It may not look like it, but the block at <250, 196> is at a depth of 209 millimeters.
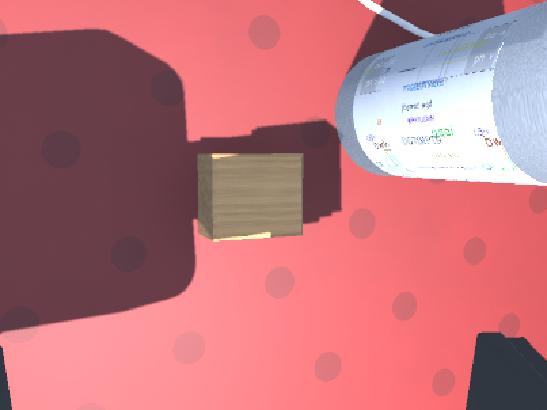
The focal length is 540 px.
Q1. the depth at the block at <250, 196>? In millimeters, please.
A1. 209 millimeters

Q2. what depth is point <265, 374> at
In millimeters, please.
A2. ~244 millimeters

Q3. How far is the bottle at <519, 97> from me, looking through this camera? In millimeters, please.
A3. ~156 millimeters

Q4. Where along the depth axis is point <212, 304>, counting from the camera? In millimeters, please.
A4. ~231 millimeters

